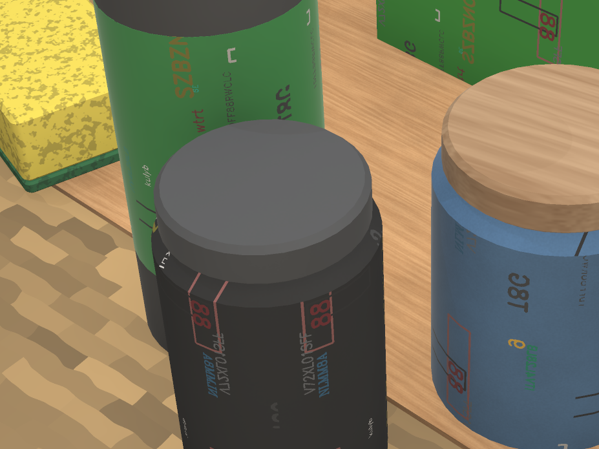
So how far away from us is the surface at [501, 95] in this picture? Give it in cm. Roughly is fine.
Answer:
About 49 cm
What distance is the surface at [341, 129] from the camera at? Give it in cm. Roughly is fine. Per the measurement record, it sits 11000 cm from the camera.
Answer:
That 11000 cm doesn't fit this picture. I'd estimate 68 cm.
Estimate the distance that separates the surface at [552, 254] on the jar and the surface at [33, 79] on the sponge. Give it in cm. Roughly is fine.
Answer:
About 29 cm
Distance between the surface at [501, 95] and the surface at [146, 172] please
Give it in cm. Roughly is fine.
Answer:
About 13 cm
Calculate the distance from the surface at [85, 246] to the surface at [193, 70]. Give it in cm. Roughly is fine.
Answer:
About 17 cm
